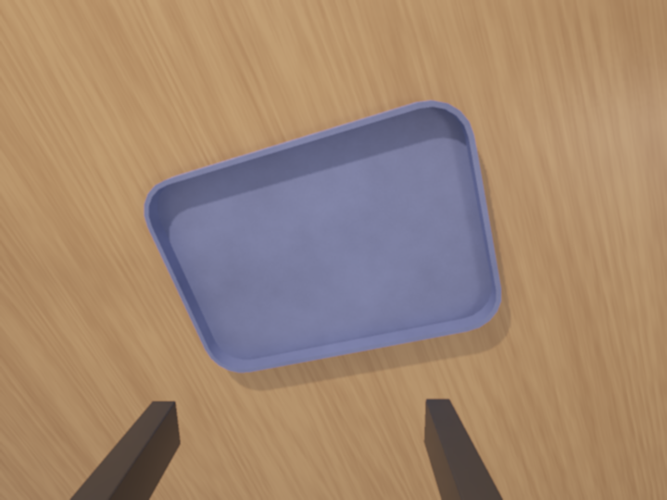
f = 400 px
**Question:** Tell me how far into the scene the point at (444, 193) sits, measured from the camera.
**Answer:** 241 mm

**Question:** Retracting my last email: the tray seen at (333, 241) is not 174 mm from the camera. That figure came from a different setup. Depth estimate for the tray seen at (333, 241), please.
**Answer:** 260 mm

